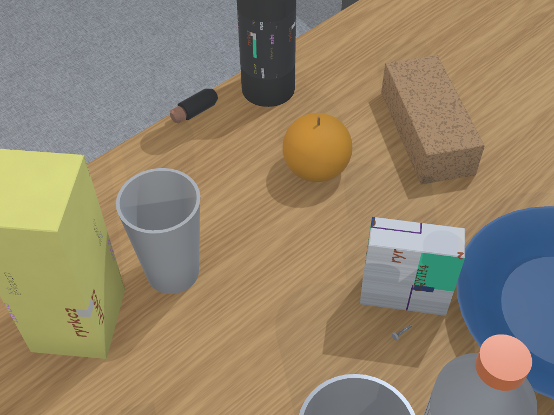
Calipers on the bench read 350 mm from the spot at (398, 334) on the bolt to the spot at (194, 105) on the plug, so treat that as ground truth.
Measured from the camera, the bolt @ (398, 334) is 693 mm away.
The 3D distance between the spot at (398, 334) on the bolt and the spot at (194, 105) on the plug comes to 350 mm.
